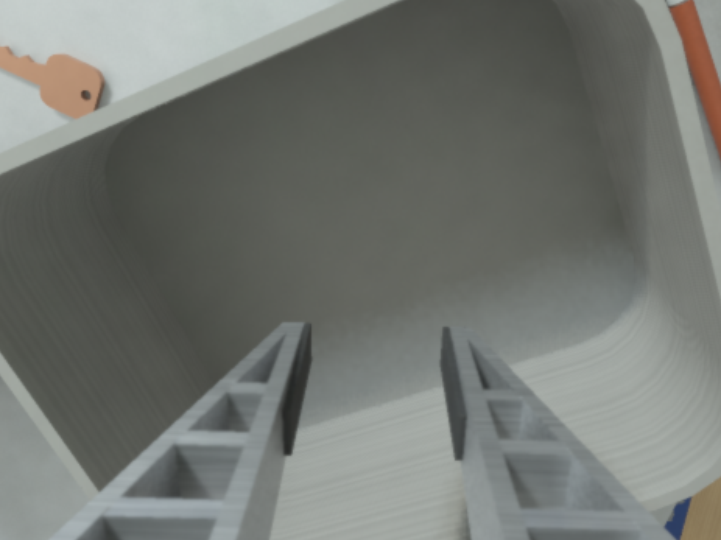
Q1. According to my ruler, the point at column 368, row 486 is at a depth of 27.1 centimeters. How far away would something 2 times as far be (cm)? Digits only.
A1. 54.2

